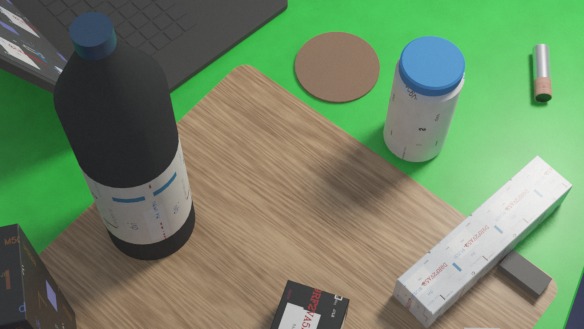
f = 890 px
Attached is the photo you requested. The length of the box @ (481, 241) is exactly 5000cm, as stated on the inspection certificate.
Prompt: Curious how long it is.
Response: That 5000cm doesn't fit this picture. I'd estimate 20cm.

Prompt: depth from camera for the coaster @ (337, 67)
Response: 97cm

